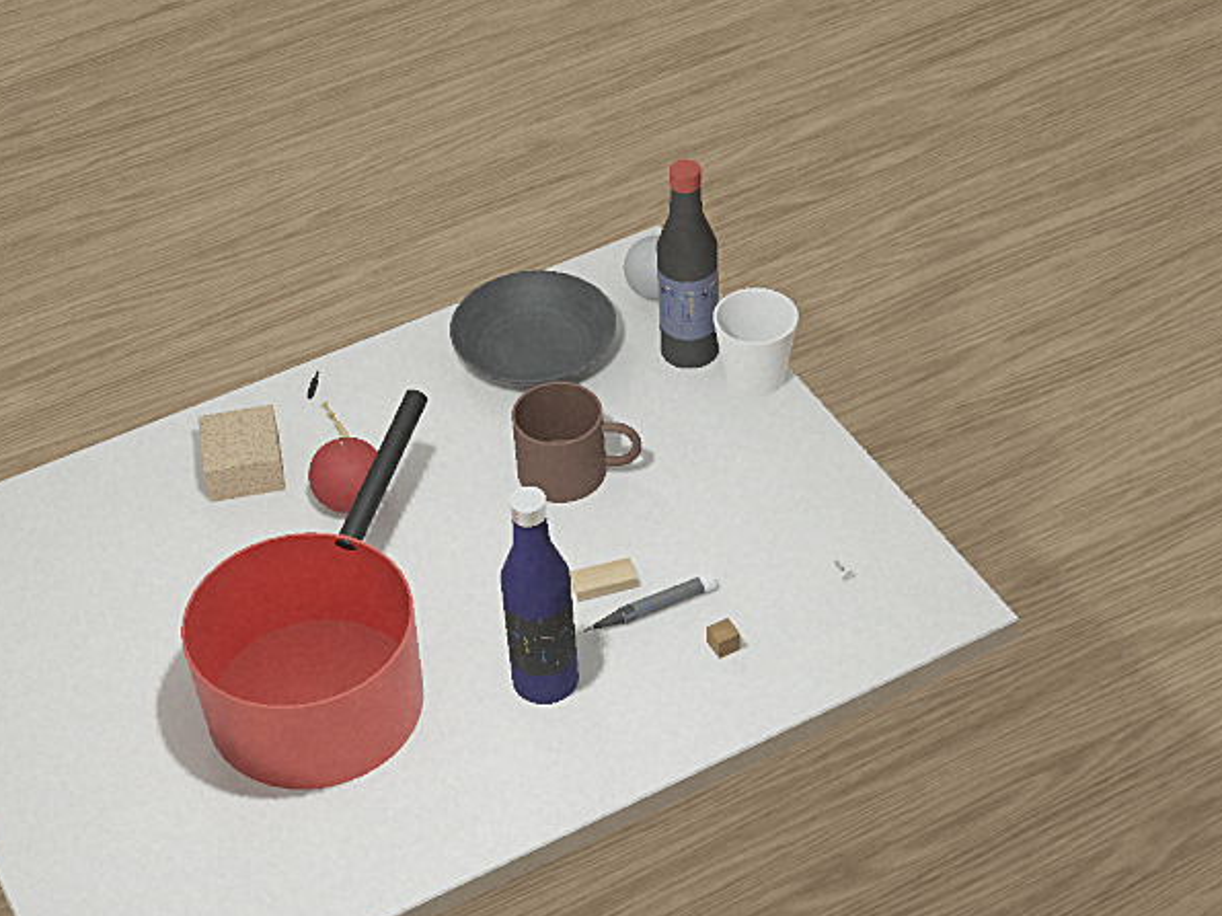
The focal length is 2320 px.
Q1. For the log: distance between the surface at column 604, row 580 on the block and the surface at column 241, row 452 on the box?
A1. 38 centimetres

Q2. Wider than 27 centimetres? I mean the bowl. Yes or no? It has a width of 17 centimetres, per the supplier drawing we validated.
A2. no

